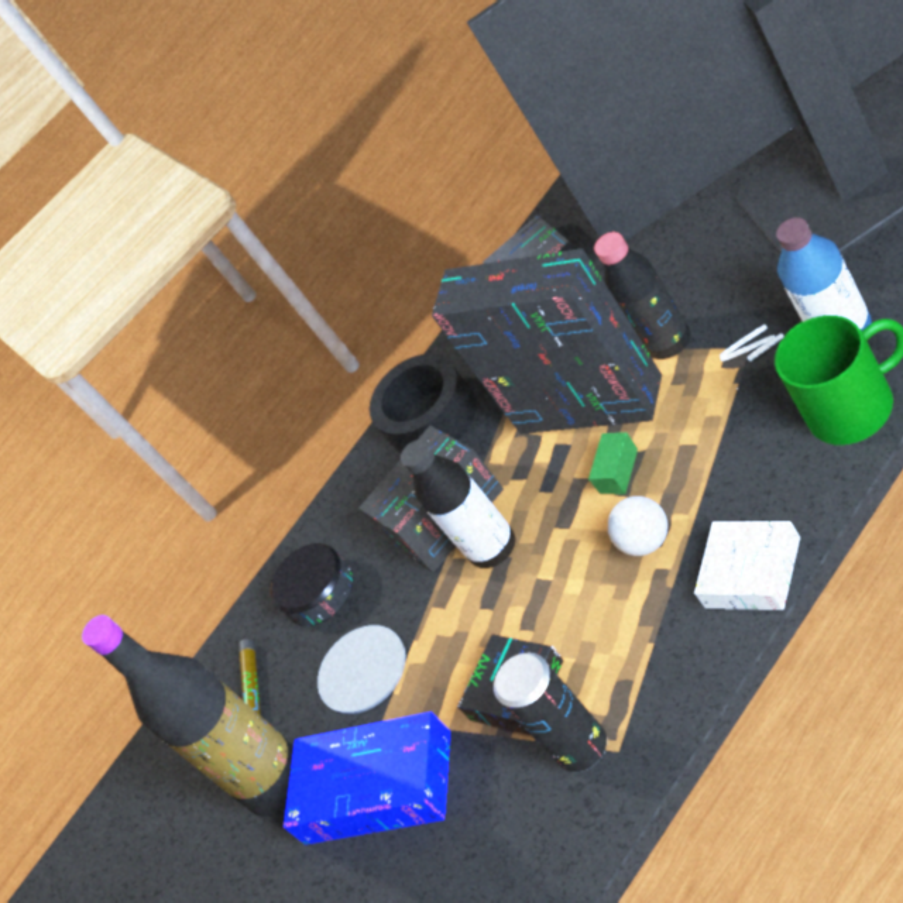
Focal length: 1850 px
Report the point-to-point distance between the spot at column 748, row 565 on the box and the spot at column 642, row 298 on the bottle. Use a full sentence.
Measured in 3D, the distance from the spot at column 748, row 565 on the box to the spot at column 642, row 298 on the bottle is 0.32 meters.
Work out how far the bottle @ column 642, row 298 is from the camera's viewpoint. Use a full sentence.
The range from the camera to the bottle @ column 642, row 298 is 1.85 meters.
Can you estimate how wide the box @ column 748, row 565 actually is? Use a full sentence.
The physical width of the box @ column 748, row 565 comes out to 0.08 meters.
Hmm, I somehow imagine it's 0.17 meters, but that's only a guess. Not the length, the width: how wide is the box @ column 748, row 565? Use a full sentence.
The width of the box @ column 748, row 565 is 0.08 meters.
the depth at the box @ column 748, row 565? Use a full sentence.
The camera sees the box @ column 748, row 565 at a depth of 1.68 meters.
